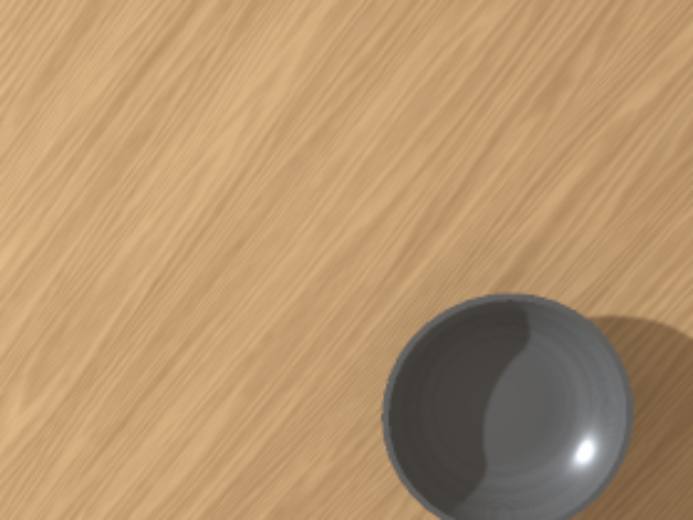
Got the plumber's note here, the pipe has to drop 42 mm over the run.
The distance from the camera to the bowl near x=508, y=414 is 414 mm.
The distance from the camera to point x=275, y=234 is 418 mm.
